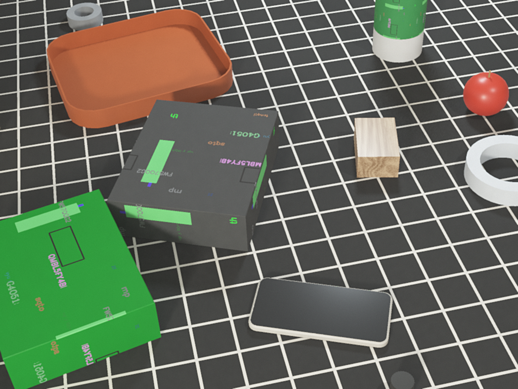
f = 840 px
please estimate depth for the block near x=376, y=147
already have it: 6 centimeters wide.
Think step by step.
Actual size = 6.0 cm (your figure)
Edges: (354, 147), (398, 147)
Size in the image = 398 - 354 = 44 px
Depth = focal length · actual size / size in the image = 840 · 6.0 / 44 = 114.5 cm
